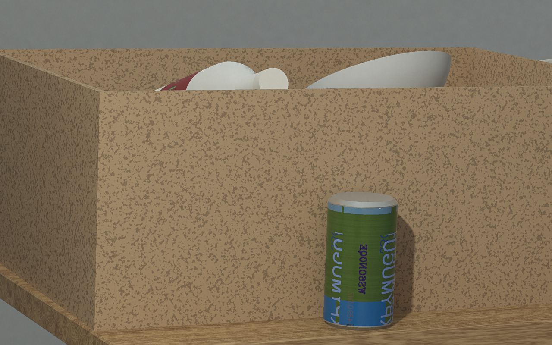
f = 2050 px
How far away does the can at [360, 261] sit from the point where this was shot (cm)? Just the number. 190
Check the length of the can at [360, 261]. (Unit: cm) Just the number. 13
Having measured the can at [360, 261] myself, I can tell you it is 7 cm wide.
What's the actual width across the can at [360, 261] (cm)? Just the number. 7
